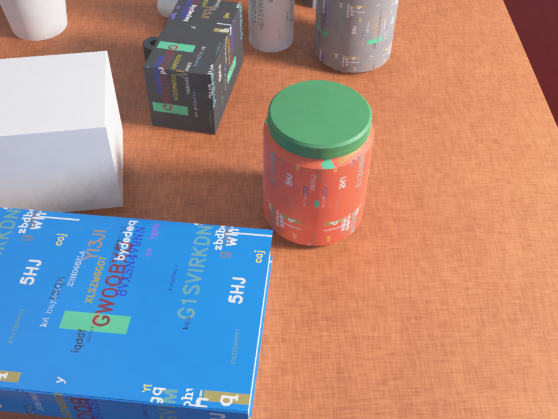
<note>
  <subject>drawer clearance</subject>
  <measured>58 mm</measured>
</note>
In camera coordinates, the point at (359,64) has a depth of 771 mm.
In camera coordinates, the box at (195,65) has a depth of 671 mm.
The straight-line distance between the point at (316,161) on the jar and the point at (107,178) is 192 mm.
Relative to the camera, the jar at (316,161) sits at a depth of 548 mm.
